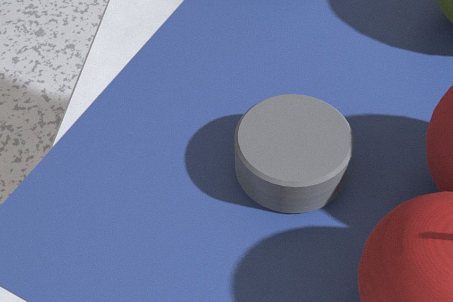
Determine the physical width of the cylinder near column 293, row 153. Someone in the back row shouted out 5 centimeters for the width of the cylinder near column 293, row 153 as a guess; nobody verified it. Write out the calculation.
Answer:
Distance ≈ 26.2 cm
Edges: (235, 153), (352, 153)
Apparent span = 352 - 235 = 117 px
Focal length ≈ 640 px
Actual span = distance * apparent span / focal length = 26.2 * 117 / 640 = 4.8 cm
